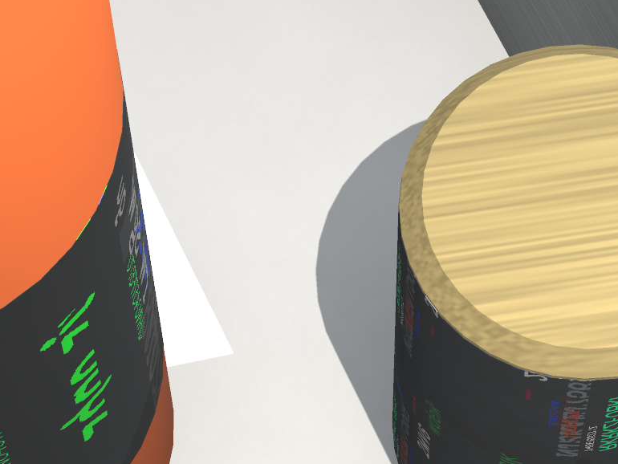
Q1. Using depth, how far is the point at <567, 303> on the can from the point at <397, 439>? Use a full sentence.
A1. The vector from the point at <567, 303> on the can to the point at <397, 439> has a length of 0.109 m.

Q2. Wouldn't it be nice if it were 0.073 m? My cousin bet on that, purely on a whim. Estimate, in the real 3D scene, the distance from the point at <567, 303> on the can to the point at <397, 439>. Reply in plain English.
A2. Straight-line distance, the point at <567, 303> on the can to the point at <397, 439>: 0.109 m.

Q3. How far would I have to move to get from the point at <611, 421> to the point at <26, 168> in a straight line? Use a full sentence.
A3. The distance from the point at <611, 421> to the point at <26, 168> is 0.139 m.

